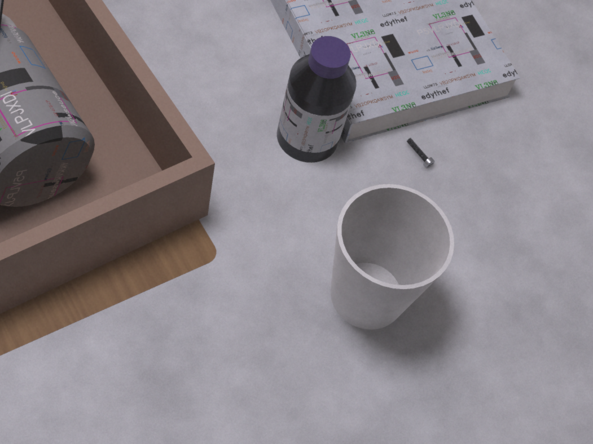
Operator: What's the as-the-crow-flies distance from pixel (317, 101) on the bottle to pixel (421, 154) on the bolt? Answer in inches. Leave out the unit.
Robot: 4.9
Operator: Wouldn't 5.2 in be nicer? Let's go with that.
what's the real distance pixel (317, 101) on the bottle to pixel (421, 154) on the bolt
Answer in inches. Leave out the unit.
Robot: 4.9
